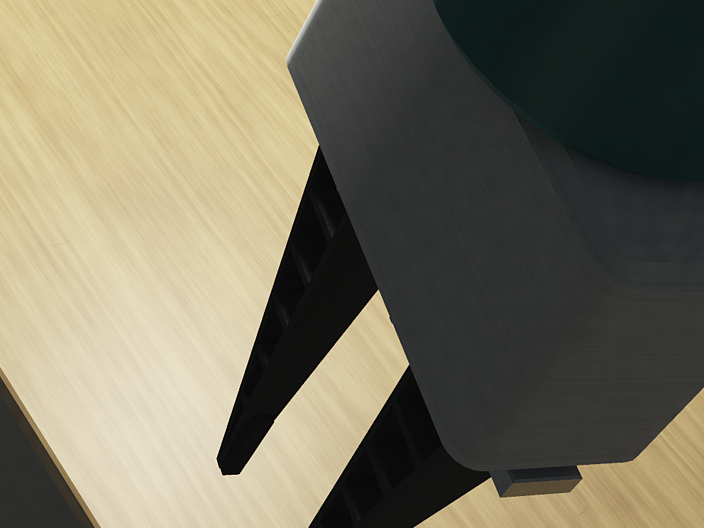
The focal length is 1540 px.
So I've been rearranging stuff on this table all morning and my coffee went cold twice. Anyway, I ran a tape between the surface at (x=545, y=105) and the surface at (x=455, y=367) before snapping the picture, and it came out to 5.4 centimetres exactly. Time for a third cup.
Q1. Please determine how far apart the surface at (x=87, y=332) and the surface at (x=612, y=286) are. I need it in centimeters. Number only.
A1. 55.5

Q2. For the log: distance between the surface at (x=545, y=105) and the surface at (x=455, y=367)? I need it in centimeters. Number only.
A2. 5.4

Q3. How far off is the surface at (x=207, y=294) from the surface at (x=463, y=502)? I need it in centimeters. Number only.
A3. 17

